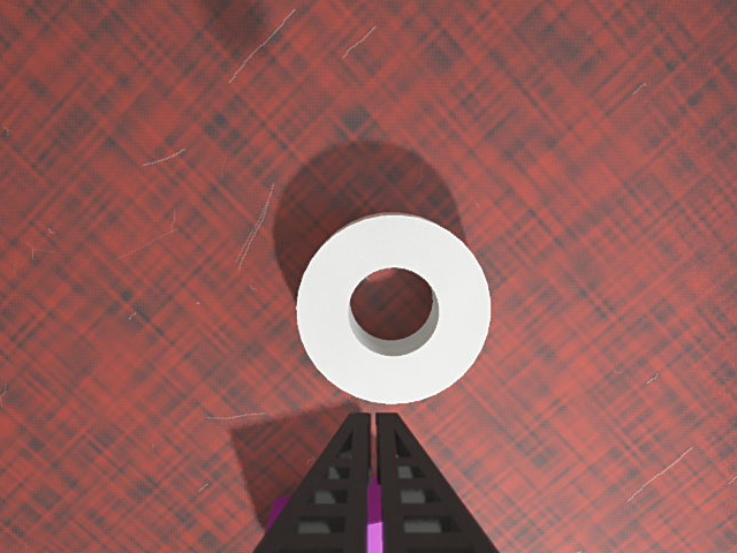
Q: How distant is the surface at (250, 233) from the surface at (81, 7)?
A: Just about 97mm.
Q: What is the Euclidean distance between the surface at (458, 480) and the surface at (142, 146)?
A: Just about 180mm.
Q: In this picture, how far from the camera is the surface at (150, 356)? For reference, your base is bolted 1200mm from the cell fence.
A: The surface at (150, 356) sits about 200mm away.
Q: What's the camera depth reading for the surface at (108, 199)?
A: 190mm or so.
